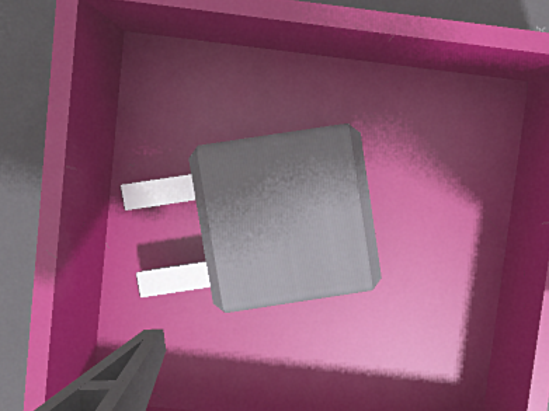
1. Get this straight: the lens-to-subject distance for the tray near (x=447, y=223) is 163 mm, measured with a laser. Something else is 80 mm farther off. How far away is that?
243 mm
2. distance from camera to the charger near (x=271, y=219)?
148 mm
